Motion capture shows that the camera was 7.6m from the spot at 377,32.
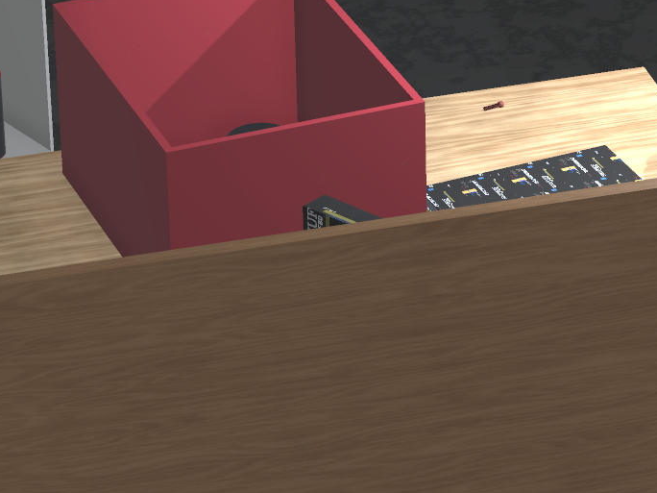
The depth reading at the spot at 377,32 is 7.6m.
